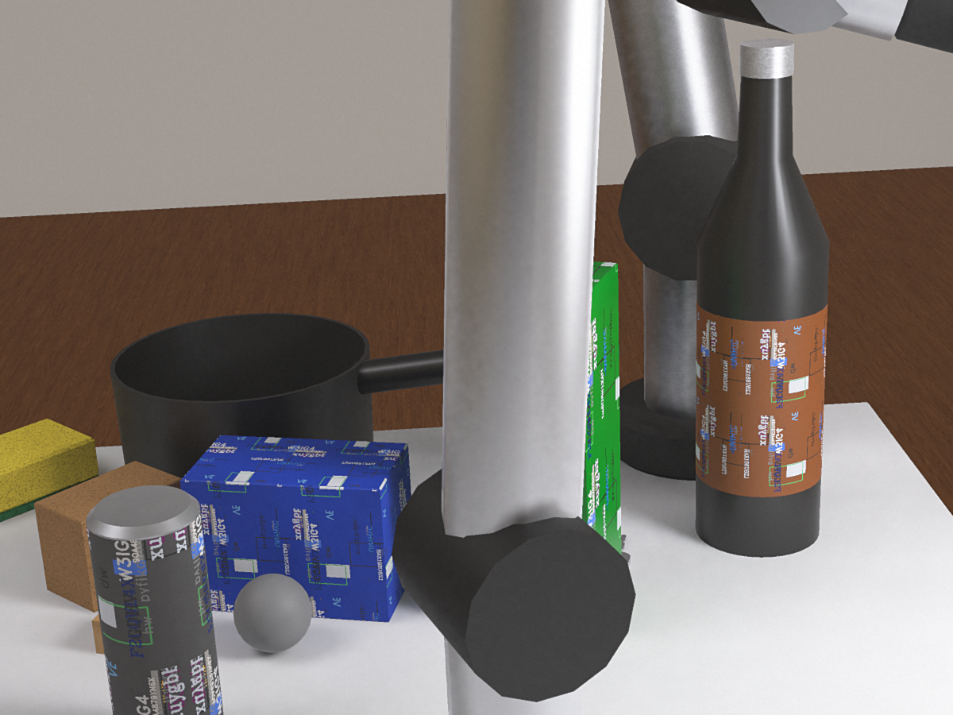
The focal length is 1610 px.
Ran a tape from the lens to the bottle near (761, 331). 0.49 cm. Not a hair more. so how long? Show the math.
0.49 cm can't be right, so I'll go by the picture.
Distance ≈ 92.7 cm
Edge pixels: (756, 557), (768, 39)
Span in pixels = sqrt((768 - 756)^2 + (557 - 39)^2) = 518 px
Physical span = distance * span in pixels / focal length = 92.7 * 518 / 1610 = 29.8 cm
